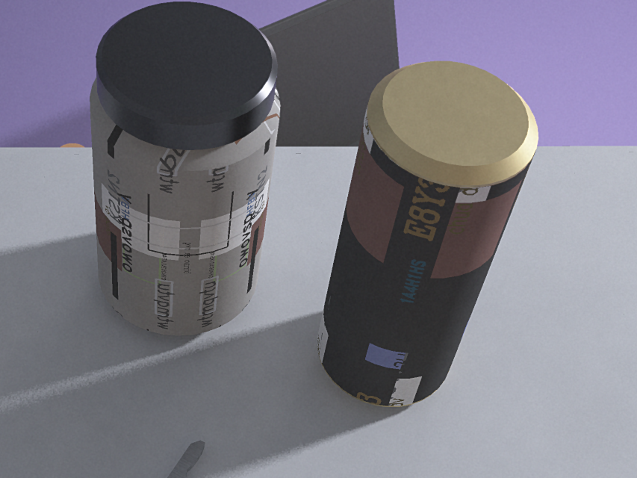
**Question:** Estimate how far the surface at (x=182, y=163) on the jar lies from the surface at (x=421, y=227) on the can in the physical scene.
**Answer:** approx. 7.9 centimetres

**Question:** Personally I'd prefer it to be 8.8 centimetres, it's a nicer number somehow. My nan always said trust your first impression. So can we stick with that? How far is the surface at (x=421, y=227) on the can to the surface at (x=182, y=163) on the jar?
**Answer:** approx. 7.9 centimetres

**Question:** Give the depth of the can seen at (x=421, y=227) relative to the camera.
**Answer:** approx. 34.1 centimetres

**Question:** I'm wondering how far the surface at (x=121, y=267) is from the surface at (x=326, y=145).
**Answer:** approx. 88.4 centimetres

